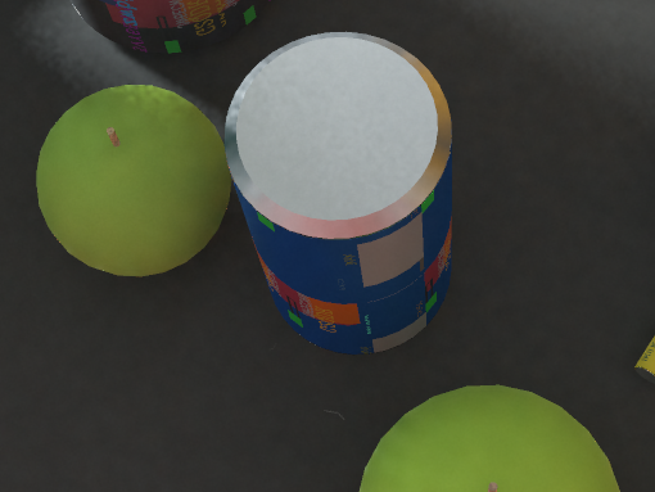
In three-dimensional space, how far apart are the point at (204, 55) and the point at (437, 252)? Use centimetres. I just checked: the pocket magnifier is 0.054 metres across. Approximately 15.2 cm
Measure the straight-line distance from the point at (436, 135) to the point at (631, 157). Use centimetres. Approximately 14.9 cm
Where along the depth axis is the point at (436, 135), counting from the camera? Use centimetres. Approximately 42.4 cm
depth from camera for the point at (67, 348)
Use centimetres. Approximately 53.9 cm
